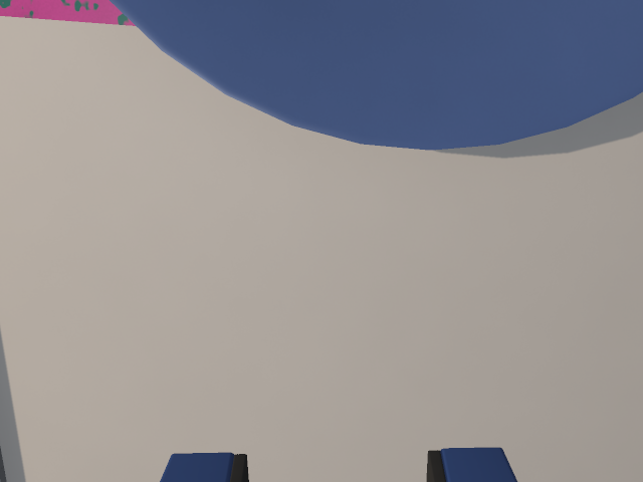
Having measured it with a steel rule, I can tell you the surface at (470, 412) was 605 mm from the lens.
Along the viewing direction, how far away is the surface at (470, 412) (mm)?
605 mm.

